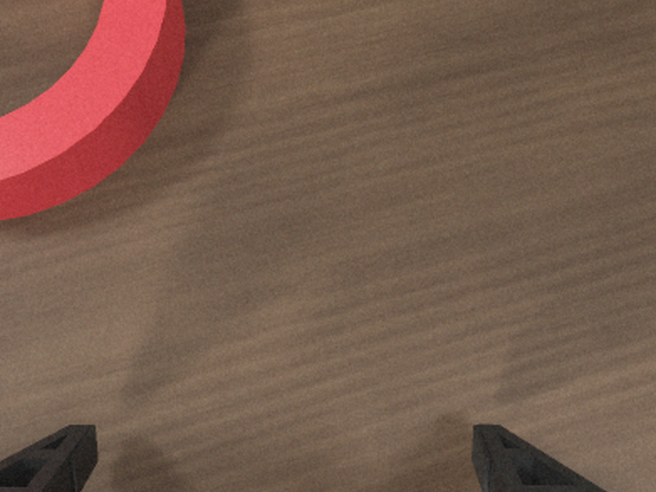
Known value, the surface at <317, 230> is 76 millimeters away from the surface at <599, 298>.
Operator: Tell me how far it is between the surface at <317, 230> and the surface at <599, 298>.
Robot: 76 millimeters
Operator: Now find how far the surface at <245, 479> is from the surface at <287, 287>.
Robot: 48 millimeters
